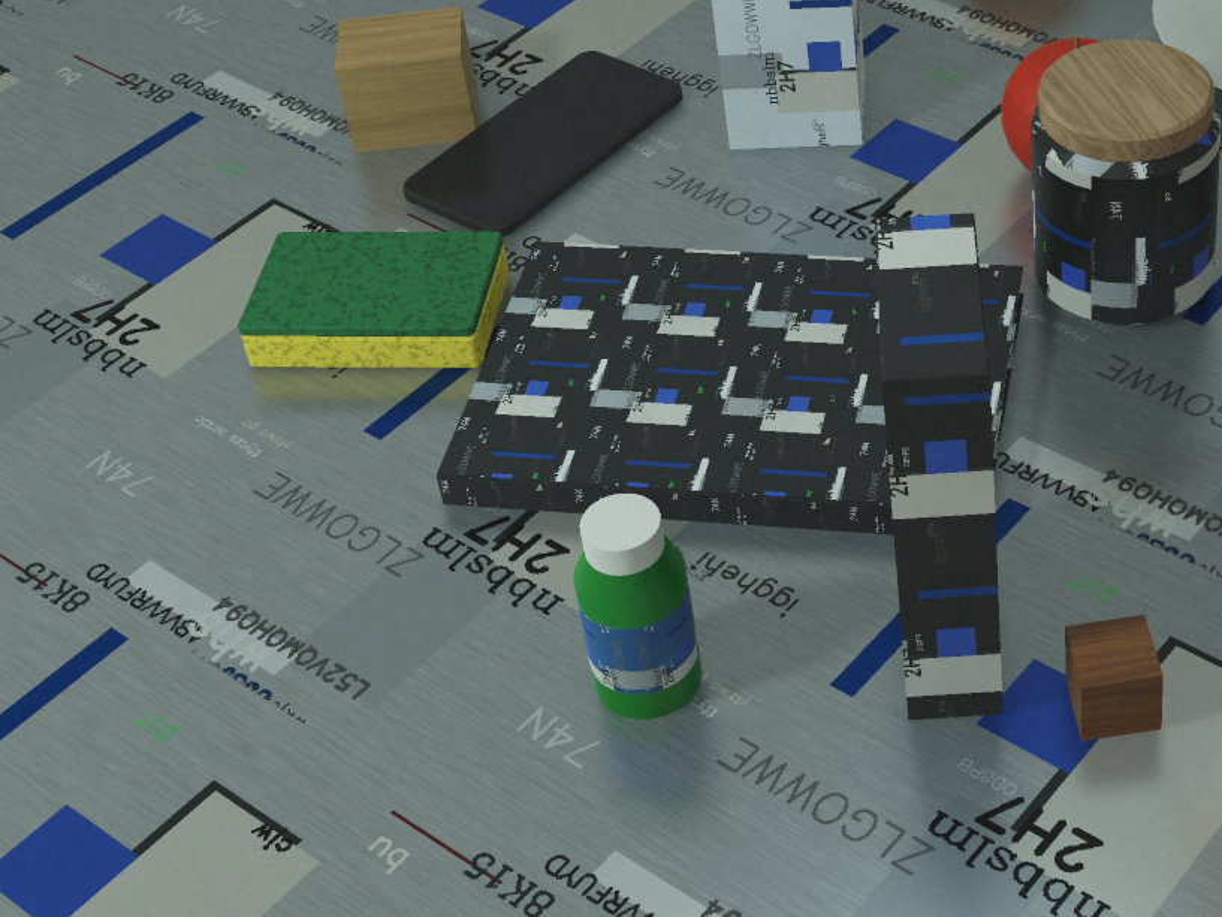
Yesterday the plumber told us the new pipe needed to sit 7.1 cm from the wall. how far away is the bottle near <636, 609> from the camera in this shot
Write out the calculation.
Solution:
Actual span ~ 4.2 cm
Edge pixels: (580, 617), (690, 595)
Apparent span = sqrt((690 - 580)**2 + (617 - 595)**2) = 112 px
Focal length ~ 2320 px
Distance from the camera = focal length * actual span / apparent span = 2320 * 4.2 / 112 = 87.0 cm
